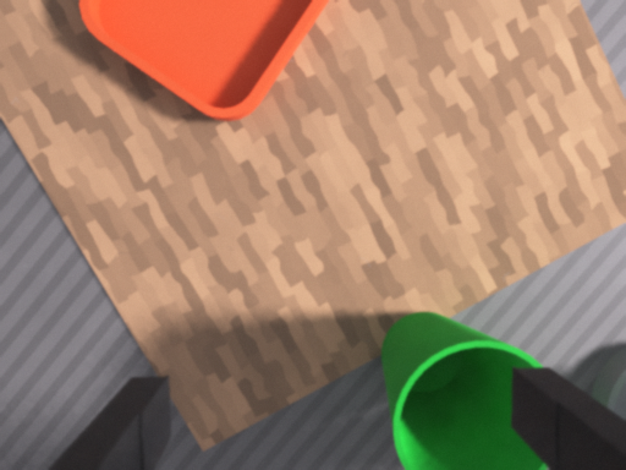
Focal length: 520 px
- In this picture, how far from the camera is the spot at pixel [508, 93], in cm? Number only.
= 34.4
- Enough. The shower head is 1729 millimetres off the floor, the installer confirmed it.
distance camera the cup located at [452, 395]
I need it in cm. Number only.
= 34.5
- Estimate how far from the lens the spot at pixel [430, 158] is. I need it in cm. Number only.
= 34.7
